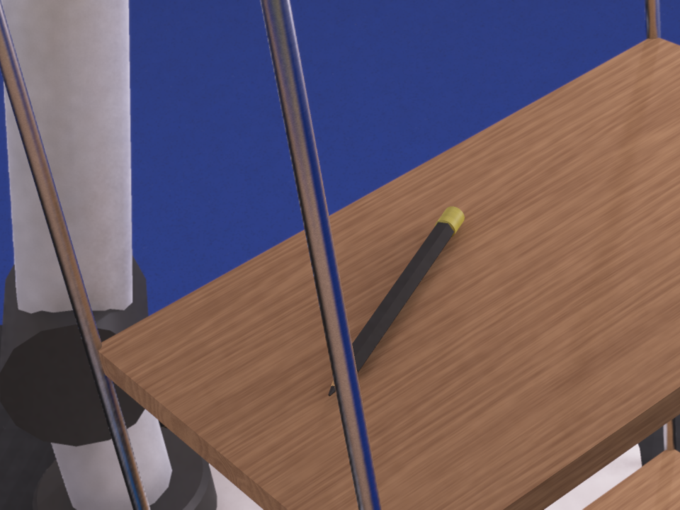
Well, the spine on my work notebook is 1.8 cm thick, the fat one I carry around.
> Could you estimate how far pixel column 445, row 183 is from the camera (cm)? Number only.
81.5
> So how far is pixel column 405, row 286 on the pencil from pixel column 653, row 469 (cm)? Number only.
40.2
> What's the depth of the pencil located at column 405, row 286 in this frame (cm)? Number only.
73.2
